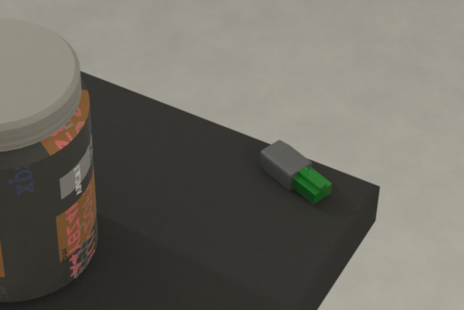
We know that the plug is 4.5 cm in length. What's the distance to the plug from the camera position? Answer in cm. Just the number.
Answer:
80.1
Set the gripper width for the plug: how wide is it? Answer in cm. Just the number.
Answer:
2
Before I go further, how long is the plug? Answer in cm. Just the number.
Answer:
4.5
